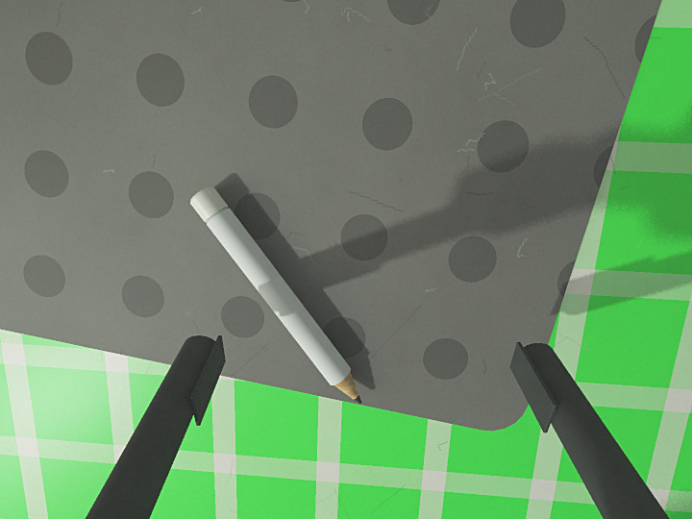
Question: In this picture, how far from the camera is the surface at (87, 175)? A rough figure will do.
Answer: approximately 6in

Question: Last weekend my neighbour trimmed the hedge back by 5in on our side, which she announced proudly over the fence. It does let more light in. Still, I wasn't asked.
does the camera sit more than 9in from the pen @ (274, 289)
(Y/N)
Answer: N

